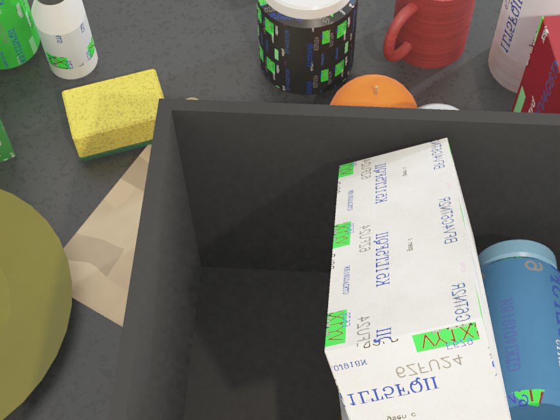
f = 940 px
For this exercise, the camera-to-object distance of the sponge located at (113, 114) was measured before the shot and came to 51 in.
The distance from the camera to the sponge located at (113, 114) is 51 in.
